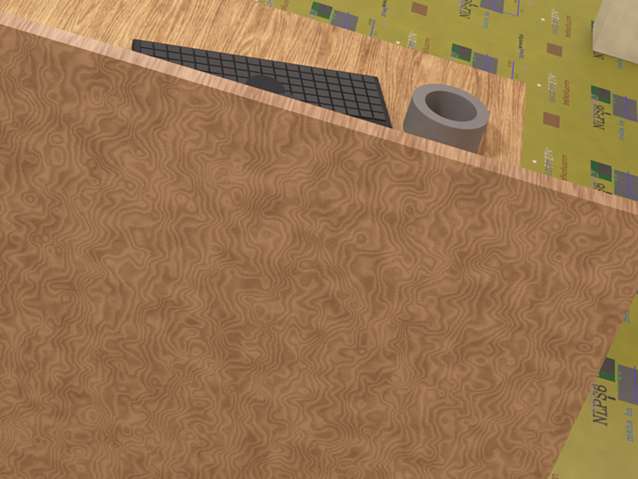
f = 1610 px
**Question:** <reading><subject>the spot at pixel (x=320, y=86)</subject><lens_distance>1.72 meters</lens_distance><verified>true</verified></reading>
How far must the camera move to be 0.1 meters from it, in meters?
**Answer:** 1.62 meters.

